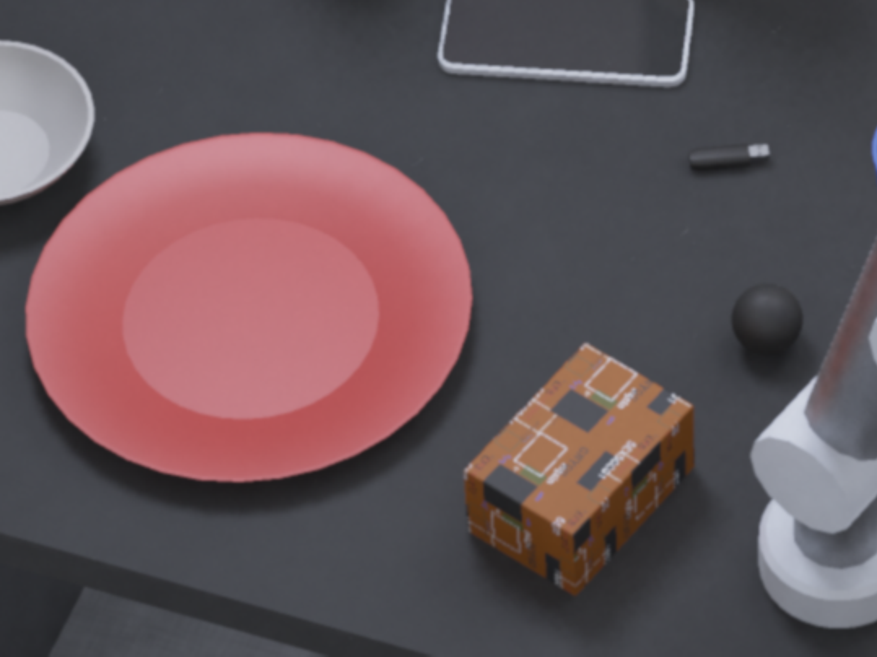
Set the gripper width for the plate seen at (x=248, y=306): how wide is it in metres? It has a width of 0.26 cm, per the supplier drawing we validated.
Roughly 0.26 m. The 0.26 cm figure must have the wrong number or unit.
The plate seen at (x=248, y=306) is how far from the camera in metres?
3.22 m
